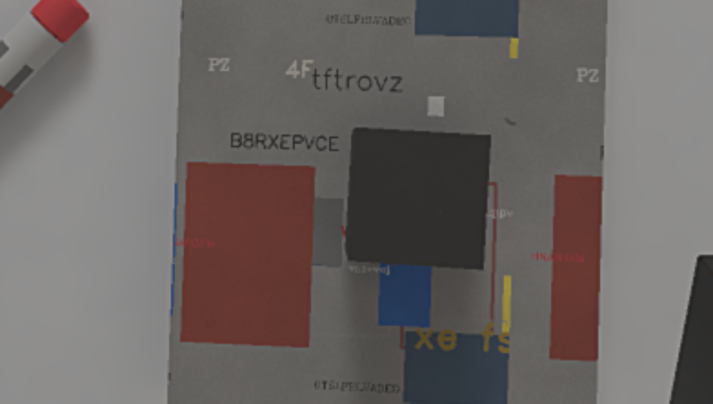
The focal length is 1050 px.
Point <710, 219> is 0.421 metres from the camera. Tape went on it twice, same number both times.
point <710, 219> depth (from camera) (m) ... 0.421
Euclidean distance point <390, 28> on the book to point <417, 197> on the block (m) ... 0.075
